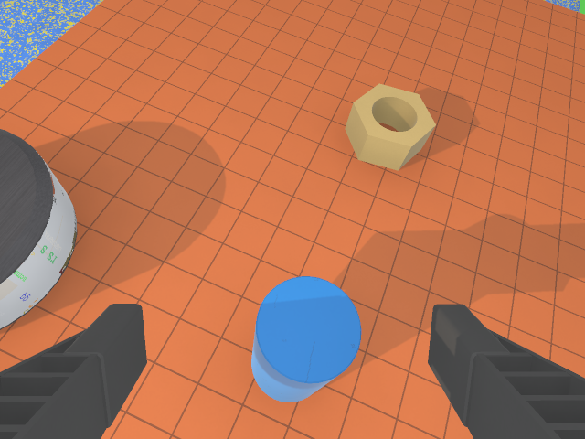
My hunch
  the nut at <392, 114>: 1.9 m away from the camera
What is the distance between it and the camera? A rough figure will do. 0.23 m
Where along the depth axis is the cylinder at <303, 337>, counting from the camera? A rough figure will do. 0.11 m
